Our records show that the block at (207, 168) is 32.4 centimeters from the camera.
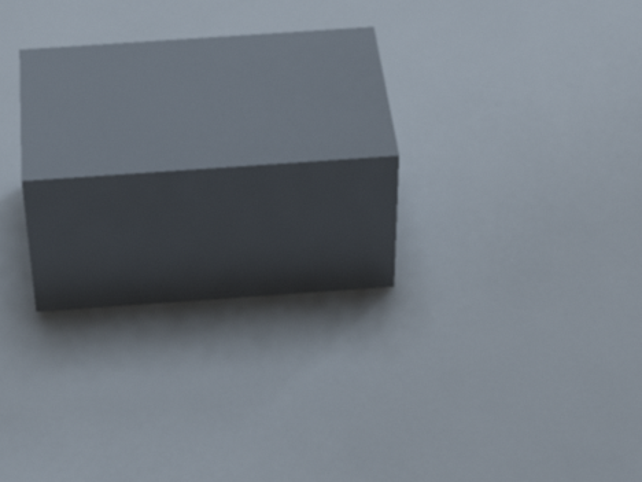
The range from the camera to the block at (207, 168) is 32.4 centimeters.
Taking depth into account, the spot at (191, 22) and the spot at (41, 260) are 7.2 centimeters apart.
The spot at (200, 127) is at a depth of 33 centimeters.
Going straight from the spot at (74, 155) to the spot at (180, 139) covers 1.5 centimeters.
